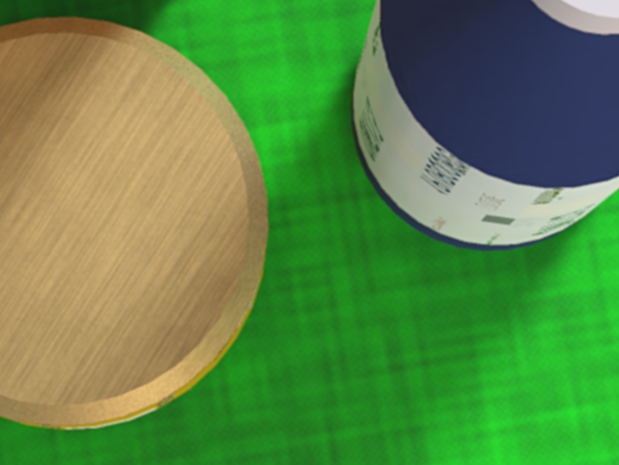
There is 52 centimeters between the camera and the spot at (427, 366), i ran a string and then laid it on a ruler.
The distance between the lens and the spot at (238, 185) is 49 centimeters.
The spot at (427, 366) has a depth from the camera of 52 centimeters.
